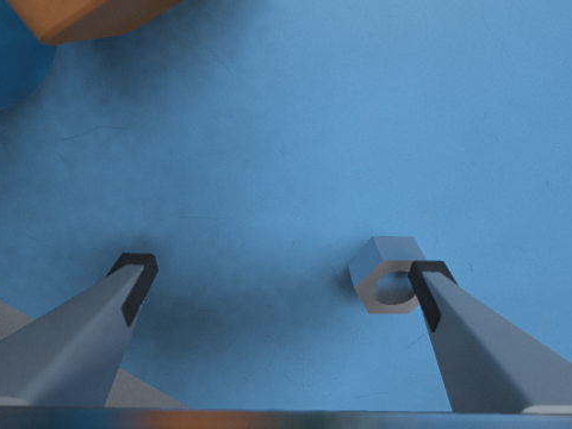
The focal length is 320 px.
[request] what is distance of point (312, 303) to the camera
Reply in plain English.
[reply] The depth of point (312, 303) is 0.133 metres.
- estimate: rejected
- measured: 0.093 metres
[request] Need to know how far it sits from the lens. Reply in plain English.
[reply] Relative to the camera, point (312, 303) sits at a depth of 0.093 metres.
